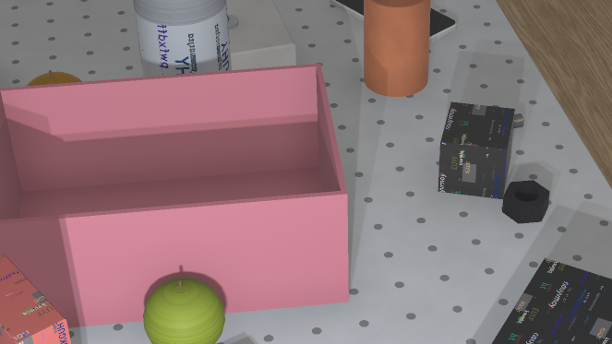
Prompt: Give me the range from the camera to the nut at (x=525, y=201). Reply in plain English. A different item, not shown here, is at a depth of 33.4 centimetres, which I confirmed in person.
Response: 117.7 centimetres from the camera.

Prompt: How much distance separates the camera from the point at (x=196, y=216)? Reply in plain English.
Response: Close to 103.1 centimetres.

